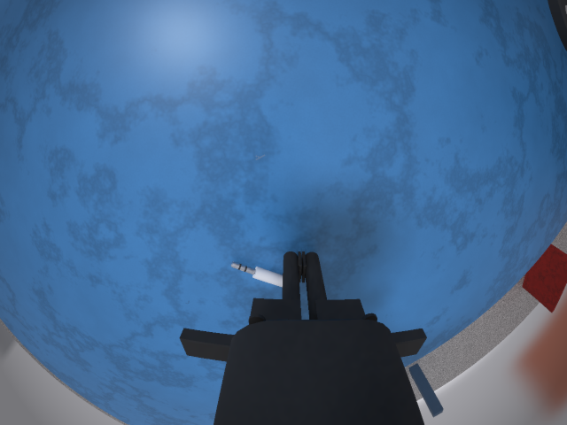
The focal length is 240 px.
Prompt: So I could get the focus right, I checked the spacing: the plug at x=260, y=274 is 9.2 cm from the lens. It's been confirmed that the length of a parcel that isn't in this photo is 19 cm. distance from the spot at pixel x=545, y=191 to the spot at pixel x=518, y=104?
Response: The segment joining the spot at pixel x=545, y=191 and the spot at pixel x=518, y=104 has a length of 9.2 cm.

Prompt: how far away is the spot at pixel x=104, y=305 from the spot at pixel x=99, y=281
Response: As the crow flies, the spot at pixel x=99, y=281 to the spot at pixel x=104, y=305 is 1.8 cm.

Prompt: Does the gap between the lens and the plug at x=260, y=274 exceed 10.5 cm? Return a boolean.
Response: false

